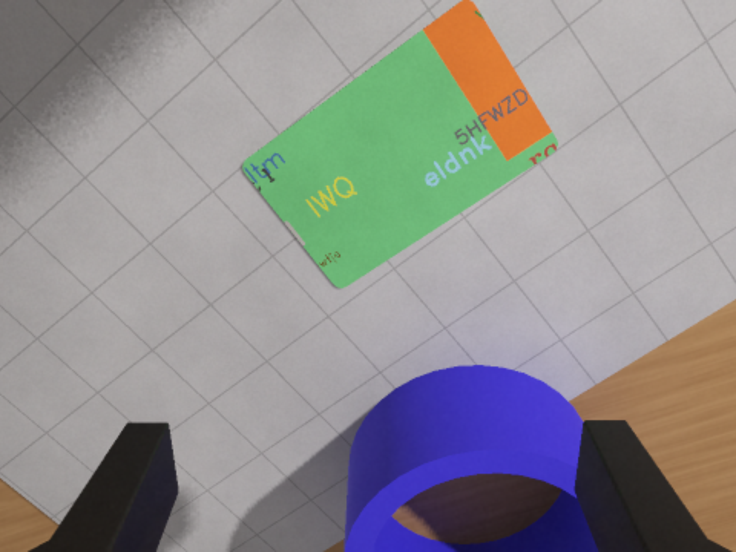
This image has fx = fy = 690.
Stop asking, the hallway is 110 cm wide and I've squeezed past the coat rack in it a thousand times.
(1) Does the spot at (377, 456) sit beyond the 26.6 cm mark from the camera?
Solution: No
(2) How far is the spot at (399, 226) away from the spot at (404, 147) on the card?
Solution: 2.6 cm
